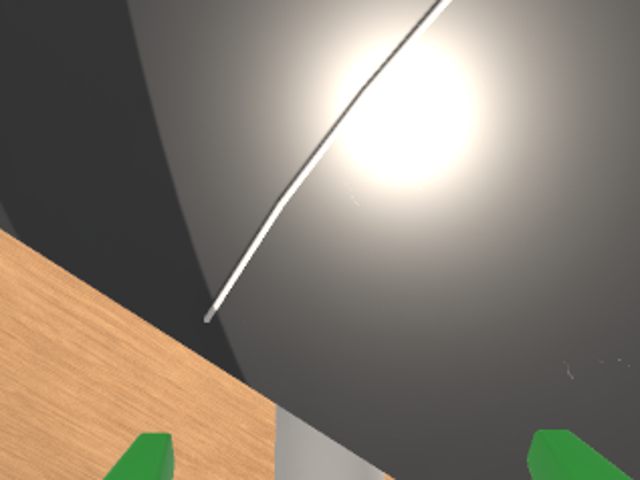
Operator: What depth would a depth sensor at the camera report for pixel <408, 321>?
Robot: 0.345 m
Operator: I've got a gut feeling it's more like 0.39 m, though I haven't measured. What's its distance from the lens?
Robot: 0.345 m
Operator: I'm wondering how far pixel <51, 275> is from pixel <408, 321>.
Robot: 1.02 m
